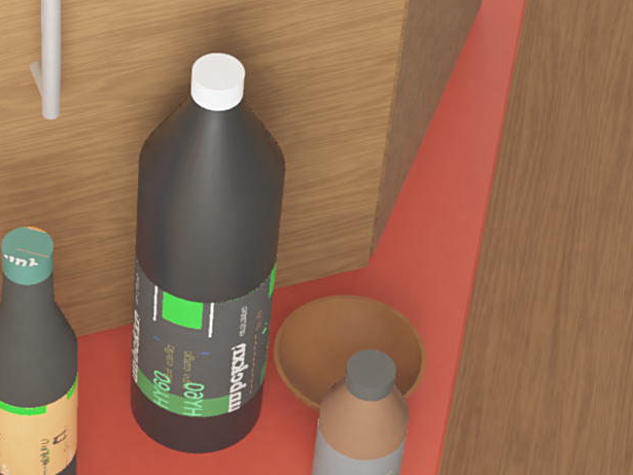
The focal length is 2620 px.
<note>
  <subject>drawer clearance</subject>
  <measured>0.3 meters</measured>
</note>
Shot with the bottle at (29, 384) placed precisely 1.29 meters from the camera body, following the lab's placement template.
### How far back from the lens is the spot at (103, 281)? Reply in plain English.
The distance between the lens and the spot at (103, 281) is 1.43 meters.

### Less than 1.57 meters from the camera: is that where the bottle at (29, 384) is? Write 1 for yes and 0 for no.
1

